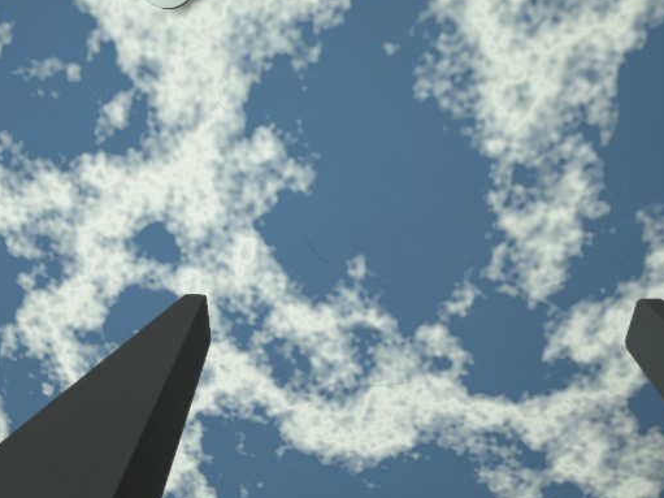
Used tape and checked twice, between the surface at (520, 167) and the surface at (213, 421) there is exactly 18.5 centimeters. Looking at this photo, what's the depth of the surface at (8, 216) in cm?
around 24.2 centimeters

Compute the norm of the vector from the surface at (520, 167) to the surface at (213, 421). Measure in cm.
18.5 centimeters

